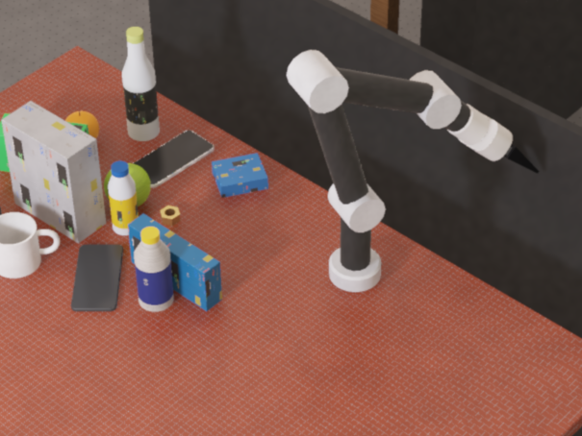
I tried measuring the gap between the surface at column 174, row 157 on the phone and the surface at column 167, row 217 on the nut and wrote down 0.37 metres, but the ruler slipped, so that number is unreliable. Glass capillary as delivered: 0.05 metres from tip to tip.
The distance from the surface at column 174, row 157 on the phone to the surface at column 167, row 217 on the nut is 0.18 metres.
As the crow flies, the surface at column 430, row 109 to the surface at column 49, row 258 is 0.72 metres.
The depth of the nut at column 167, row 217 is 2.98 metres.
